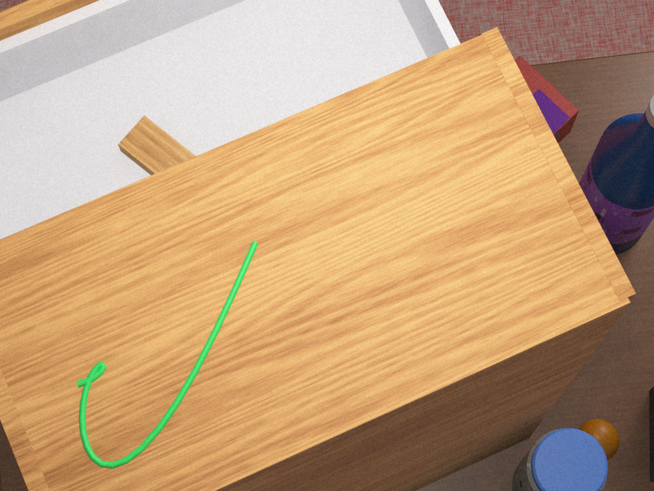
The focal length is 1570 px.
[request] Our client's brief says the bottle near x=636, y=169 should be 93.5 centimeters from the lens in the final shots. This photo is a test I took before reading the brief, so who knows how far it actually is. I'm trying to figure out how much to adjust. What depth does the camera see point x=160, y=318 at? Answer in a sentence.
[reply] I'd estimate 95.1 centimeters.
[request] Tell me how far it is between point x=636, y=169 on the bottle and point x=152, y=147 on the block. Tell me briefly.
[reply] 44.5 centimeters
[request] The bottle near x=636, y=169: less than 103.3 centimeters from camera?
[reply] No
